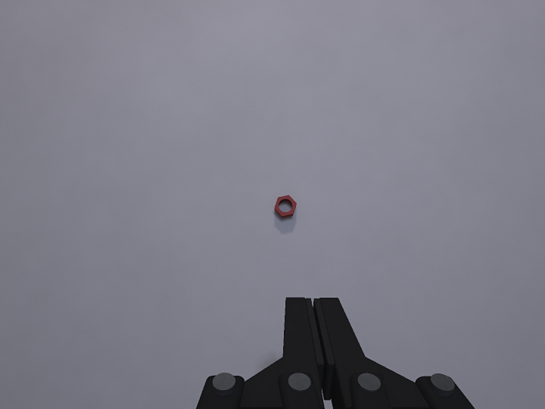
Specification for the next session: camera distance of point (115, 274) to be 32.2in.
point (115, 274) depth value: 7.5in
